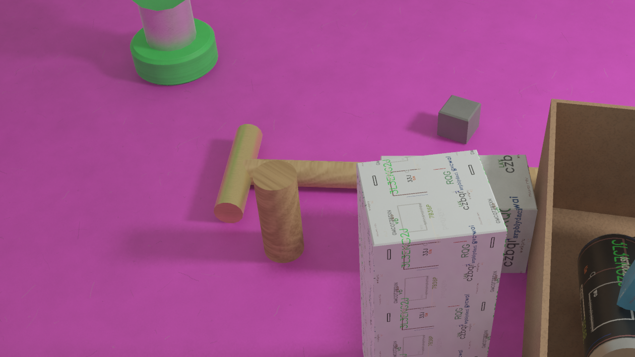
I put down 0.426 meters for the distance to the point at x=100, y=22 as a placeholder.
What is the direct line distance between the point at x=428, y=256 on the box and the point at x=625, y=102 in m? 0.467 meters or so.
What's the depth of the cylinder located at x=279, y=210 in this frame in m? About 0.622 meters from the camera.
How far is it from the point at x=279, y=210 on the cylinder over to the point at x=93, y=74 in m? Somewhere around 0.381 meters.
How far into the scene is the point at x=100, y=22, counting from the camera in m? About 0.972 meters from the camera.
